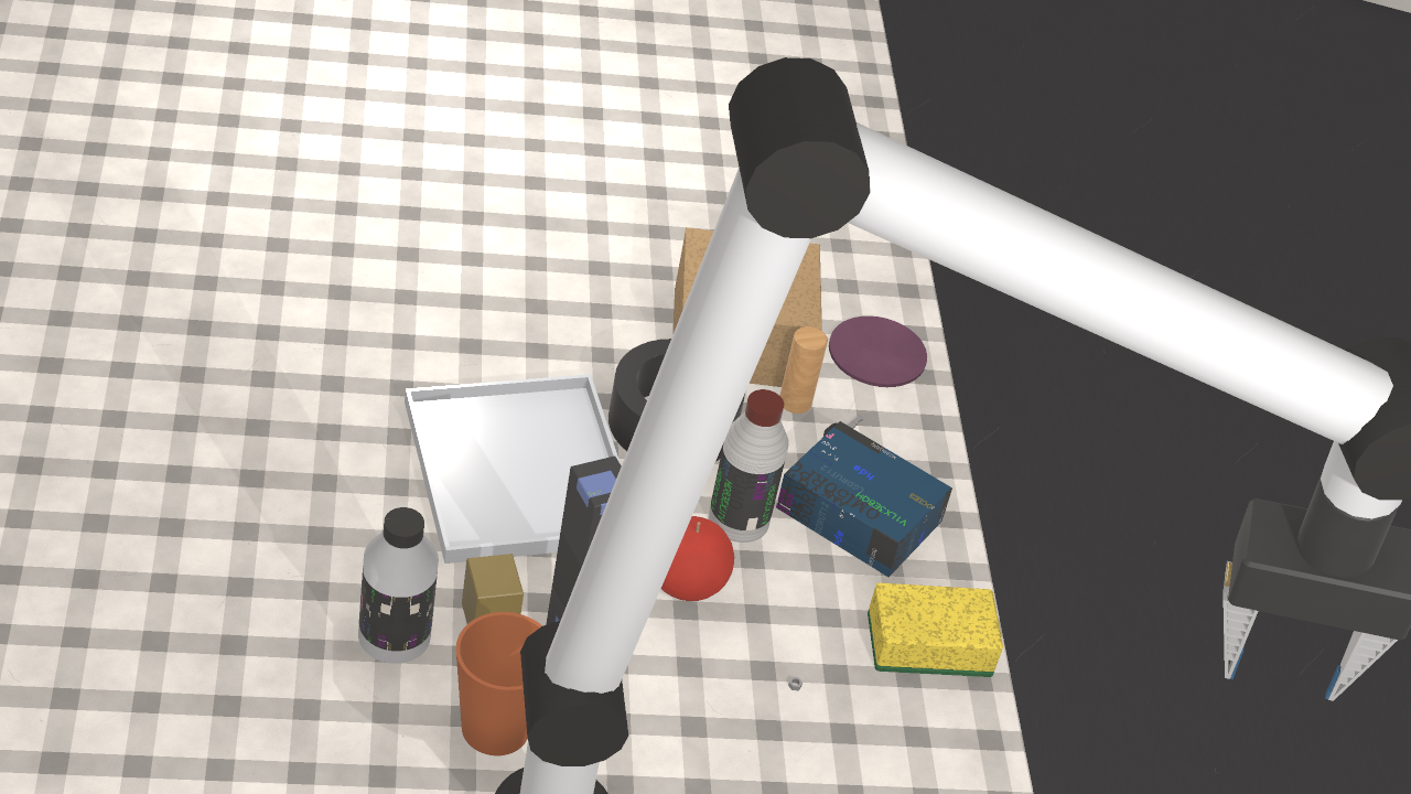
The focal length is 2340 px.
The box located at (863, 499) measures 0.12 metres across.
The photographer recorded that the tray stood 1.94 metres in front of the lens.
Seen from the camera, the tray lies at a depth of 1.94 metres.
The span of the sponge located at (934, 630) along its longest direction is 0.1 metres.
